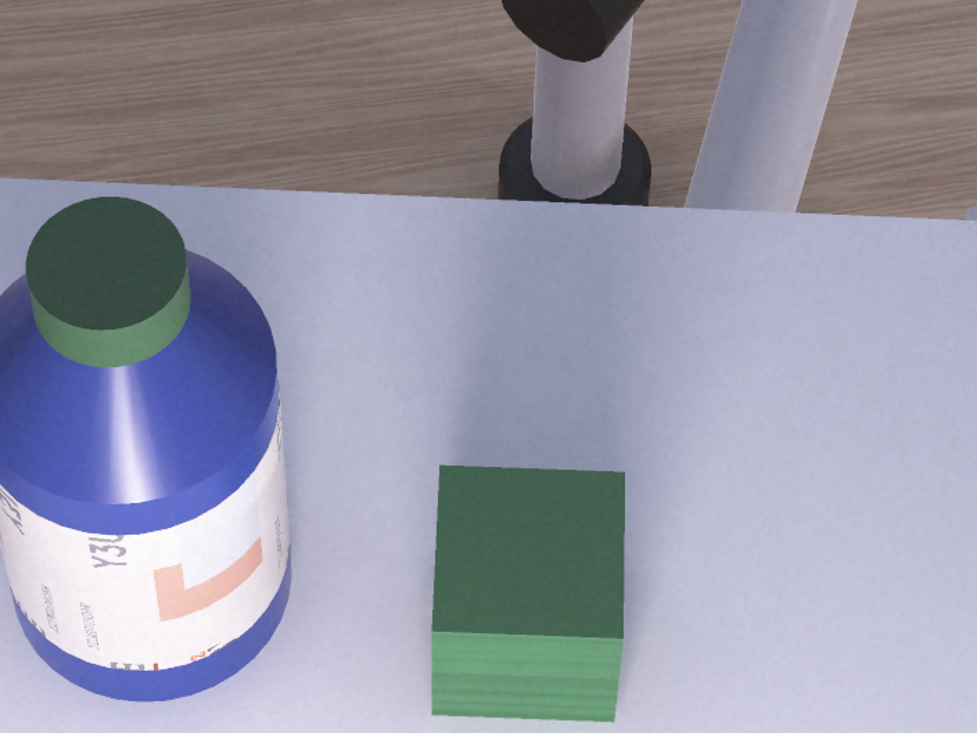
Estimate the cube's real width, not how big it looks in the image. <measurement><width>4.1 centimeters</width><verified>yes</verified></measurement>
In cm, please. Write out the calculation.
Real size = 4.1 cm (as stated)
There's nothing to calculate: the width is 4.1 cm.
